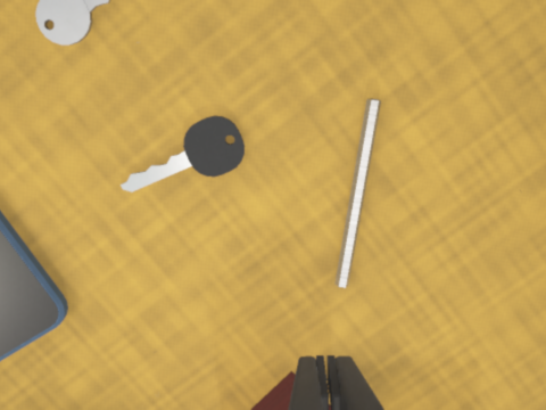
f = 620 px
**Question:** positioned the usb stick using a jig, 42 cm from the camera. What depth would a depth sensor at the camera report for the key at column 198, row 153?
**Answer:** Approx. 26.3 cm.

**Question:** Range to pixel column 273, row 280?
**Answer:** Approx. 27.9 cm.

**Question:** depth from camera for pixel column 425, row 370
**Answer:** Approx. 28.9 cm.

